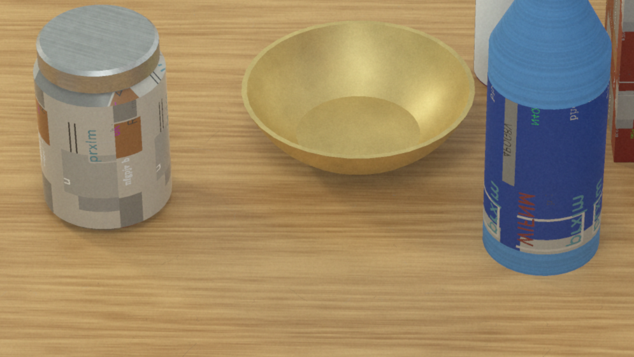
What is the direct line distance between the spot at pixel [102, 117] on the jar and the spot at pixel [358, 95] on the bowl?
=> 0.7 feet
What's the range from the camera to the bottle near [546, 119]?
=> 4.8 feet
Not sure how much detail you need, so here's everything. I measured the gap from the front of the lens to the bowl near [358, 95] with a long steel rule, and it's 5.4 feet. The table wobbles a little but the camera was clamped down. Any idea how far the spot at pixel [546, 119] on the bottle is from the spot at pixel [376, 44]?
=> 0.7 feet
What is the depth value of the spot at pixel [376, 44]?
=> 5.4 feet
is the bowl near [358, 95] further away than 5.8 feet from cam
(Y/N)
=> N
